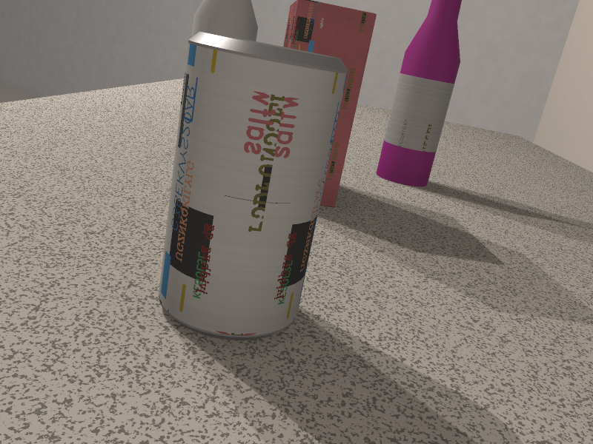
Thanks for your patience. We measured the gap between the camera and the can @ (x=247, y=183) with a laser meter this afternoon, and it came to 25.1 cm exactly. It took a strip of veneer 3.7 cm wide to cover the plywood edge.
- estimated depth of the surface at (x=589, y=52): 152 cm
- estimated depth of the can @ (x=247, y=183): 25.1 cm
